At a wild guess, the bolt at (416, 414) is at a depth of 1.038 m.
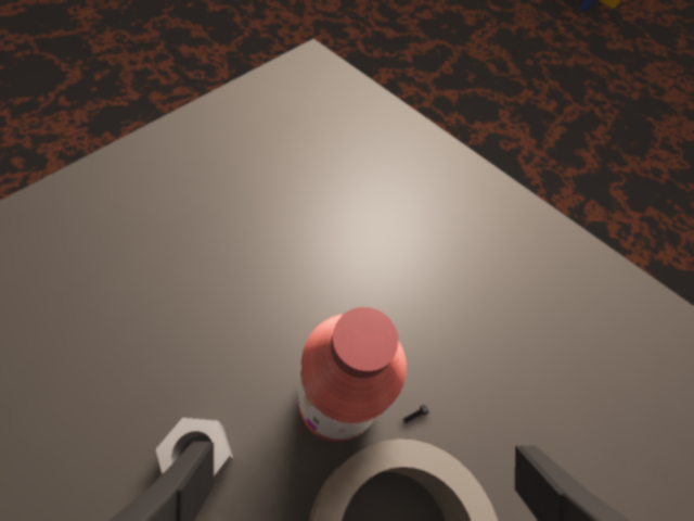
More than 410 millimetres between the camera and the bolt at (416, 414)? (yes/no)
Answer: no
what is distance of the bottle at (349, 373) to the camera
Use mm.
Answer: 192 millimetres
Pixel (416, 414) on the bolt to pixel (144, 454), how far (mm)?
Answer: 184 millimetres
